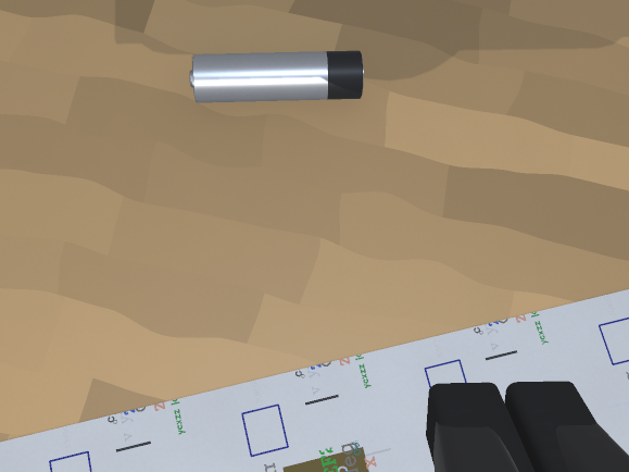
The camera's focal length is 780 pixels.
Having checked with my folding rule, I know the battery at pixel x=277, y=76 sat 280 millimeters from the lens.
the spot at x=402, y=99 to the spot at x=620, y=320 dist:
112 millimeters
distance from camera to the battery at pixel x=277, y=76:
280 millimeters
